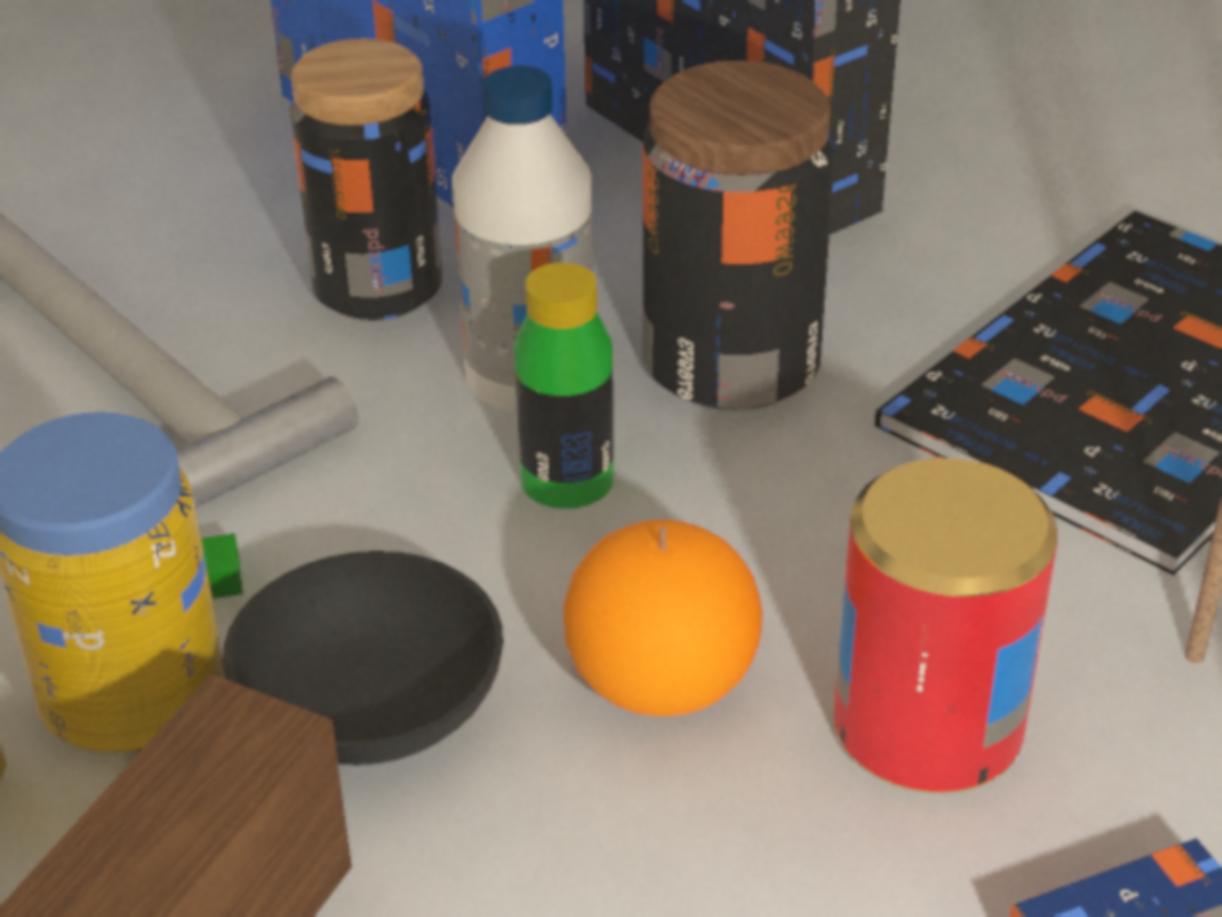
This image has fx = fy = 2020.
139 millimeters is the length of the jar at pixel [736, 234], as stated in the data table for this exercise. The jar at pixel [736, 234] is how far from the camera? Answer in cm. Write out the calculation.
Actual span ≈ 13.9 cm (as stated)
Edge pixels: (738, 62), (738, 409)
Apparent span = 409 − 62 = 347 px
Distance = focal length × actual span ÷ apparent span = 2020 × 13.9 ÷ 347 = 80.9 cm
